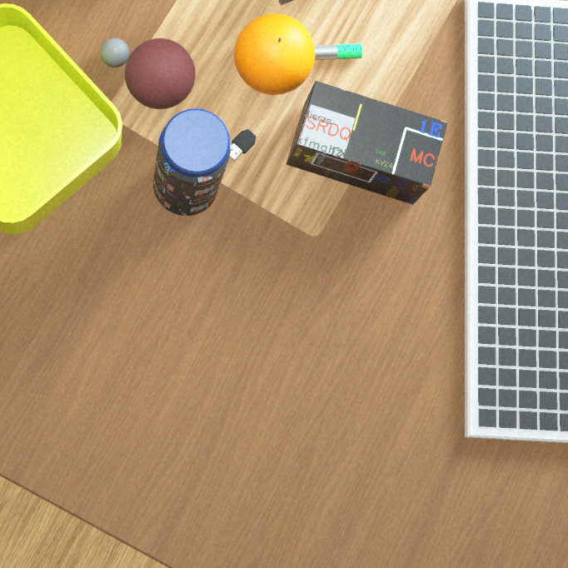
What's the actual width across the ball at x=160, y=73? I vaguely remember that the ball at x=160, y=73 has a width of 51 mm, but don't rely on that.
65 mm
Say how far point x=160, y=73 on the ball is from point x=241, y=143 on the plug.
109 mm
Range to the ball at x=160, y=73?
1198 mm
